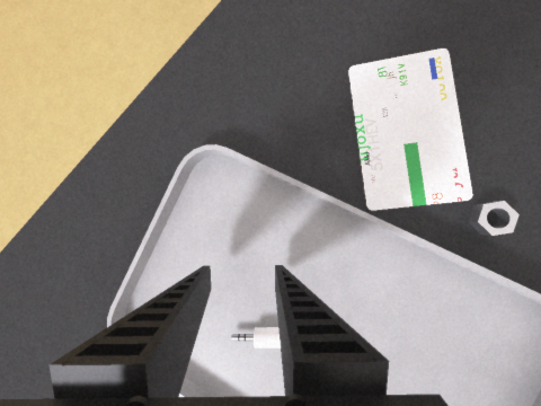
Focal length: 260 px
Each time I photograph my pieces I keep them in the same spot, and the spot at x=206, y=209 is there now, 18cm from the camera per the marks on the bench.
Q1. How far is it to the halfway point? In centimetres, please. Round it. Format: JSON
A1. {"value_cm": 9}

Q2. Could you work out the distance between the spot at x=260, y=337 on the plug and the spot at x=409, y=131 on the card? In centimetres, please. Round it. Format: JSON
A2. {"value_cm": 16}

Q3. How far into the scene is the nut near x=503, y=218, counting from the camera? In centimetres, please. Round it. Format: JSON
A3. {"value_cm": 15}

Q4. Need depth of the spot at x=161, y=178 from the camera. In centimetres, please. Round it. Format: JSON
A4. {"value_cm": 19}

